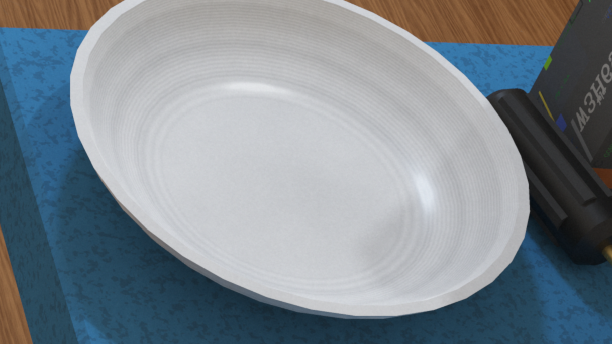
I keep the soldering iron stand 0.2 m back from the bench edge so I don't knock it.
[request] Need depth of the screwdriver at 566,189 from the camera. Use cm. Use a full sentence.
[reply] The screwdriver at 566,189 sits 44.2 cm from the camera.
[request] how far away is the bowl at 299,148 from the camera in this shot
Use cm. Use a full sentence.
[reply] The bowl at 299,148 is at a depth of 43.9 cm.
